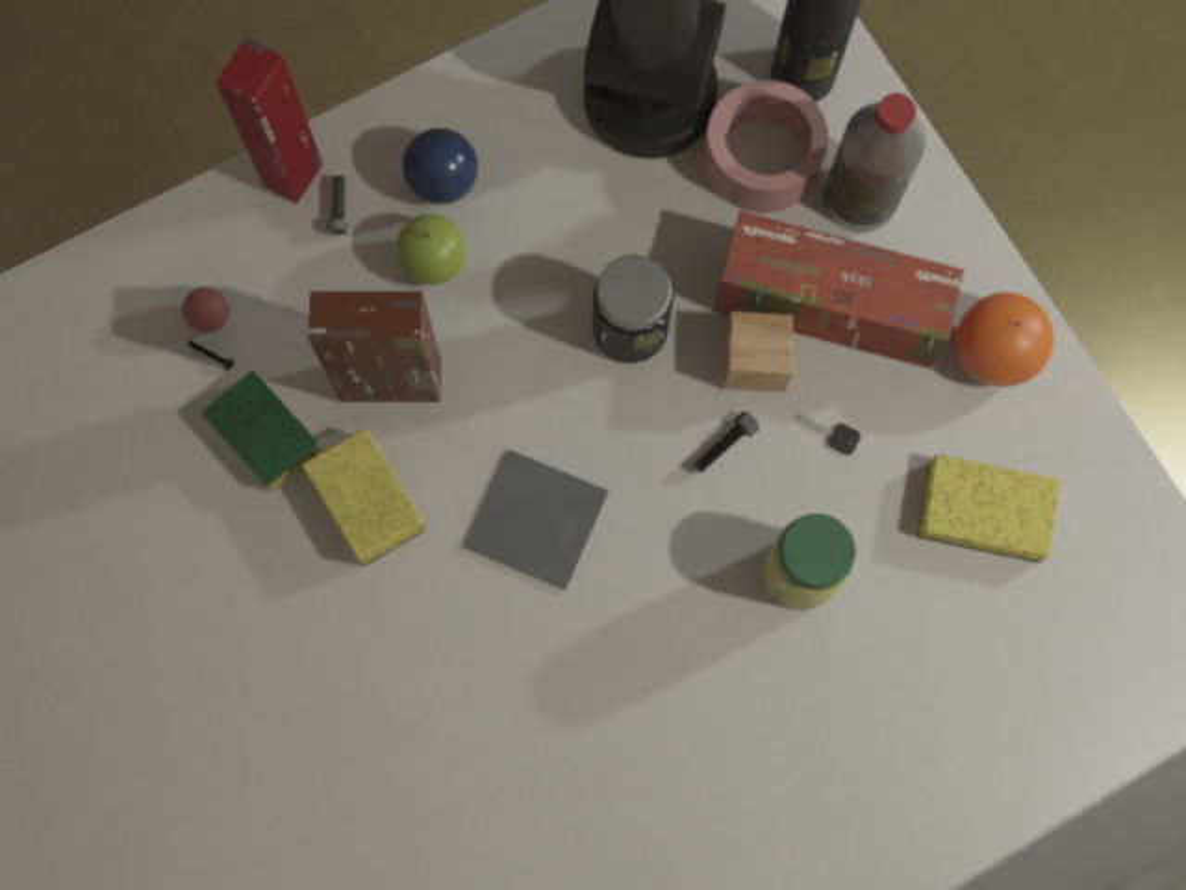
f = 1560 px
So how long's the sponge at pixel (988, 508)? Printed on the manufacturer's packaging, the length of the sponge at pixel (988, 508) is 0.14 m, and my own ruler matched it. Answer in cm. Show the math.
Real size ≈ 14.0 cm (your figure)
There's nothing to calculate: the length is 14.0 cm.
